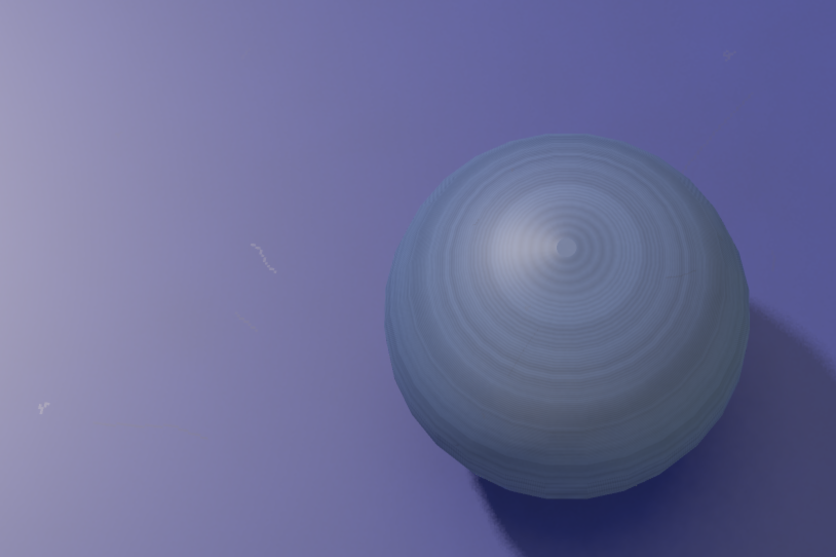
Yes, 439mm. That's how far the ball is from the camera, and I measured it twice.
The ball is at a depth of 439mm.
